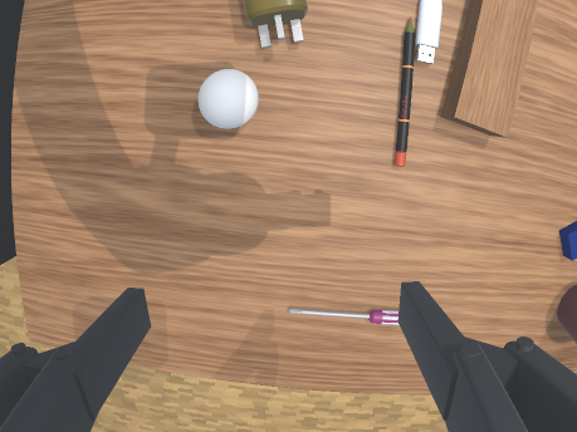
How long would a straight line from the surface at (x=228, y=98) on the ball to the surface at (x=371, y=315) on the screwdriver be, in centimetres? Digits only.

19.2

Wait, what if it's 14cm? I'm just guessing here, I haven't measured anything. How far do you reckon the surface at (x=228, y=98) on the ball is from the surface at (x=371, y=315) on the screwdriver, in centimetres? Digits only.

19.2

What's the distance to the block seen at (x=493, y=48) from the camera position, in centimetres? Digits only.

23

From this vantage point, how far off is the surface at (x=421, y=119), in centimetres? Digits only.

27.1

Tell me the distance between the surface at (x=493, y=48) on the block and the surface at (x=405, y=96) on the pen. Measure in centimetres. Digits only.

7.3

